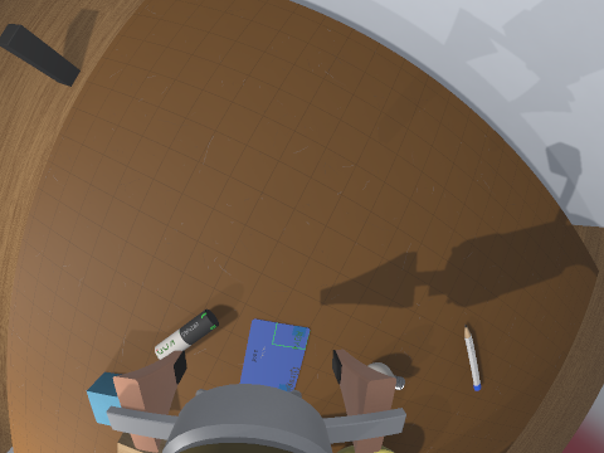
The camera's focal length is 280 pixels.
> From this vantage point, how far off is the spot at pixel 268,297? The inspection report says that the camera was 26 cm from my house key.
24.1 cm
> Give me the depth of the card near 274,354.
24.2 cm
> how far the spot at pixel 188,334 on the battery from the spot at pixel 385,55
32.8 cm
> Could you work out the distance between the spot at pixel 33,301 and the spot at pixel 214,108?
28.7 cm
